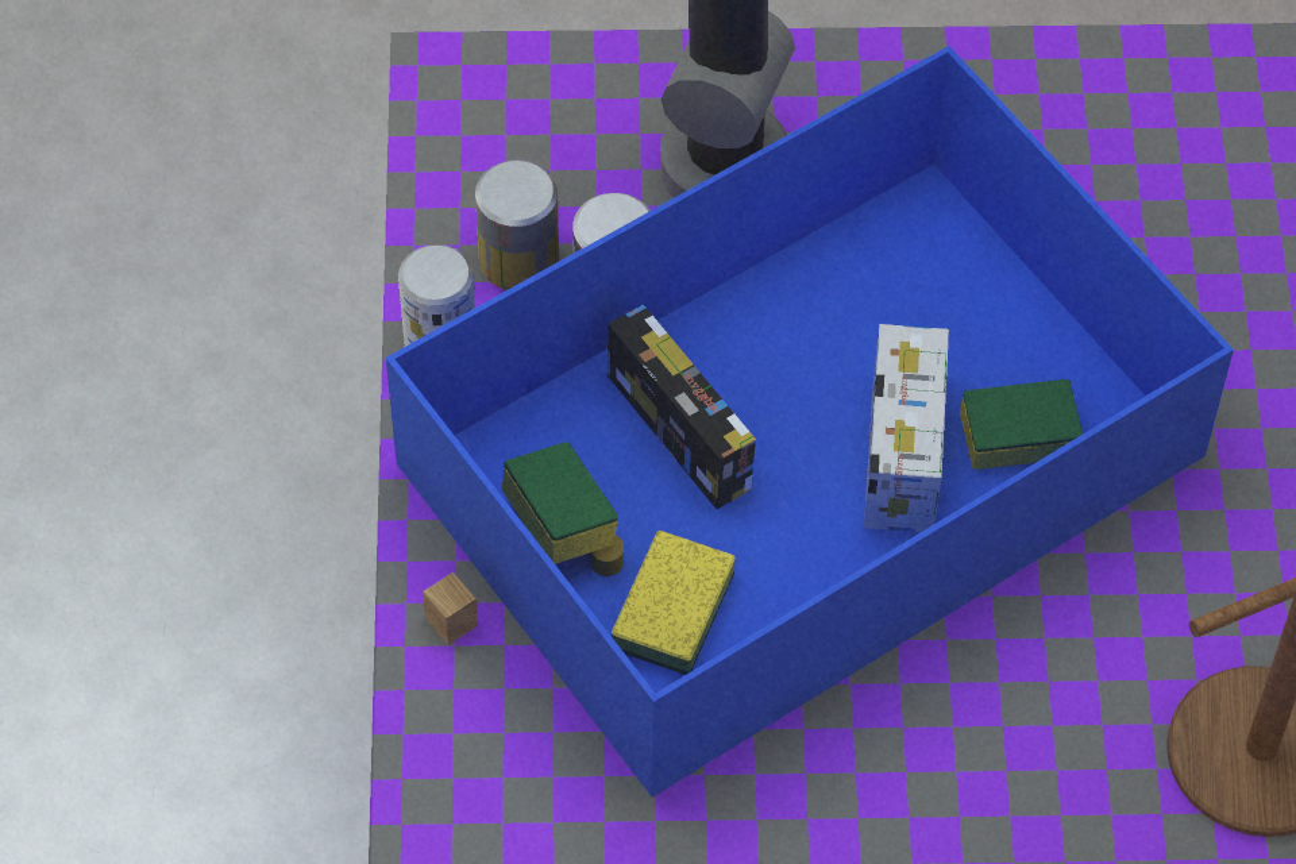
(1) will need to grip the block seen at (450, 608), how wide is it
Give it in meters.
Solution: Around 0.04 m across.
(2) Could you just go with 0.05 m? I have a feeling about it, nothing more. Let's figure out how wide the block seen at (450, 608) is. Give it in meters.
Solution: 0.04 m or so.
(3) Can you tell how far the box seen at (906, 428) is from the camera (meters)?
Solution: Approximately 3.01 m.
